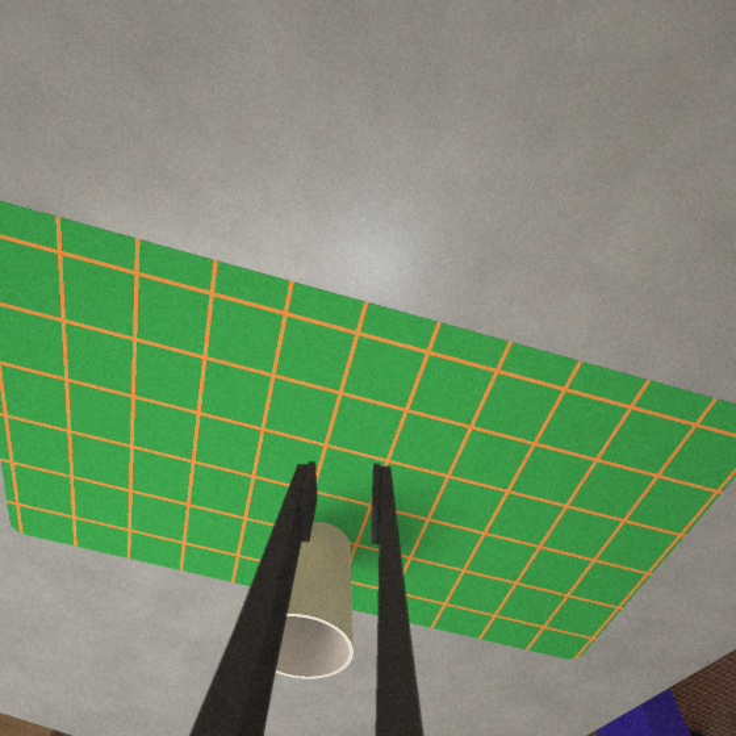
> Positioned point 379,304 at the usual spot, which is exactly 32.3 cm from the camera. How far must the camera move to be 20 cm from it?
12.3 cm
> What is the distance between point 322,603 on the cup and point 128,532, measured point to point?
21.5 cm
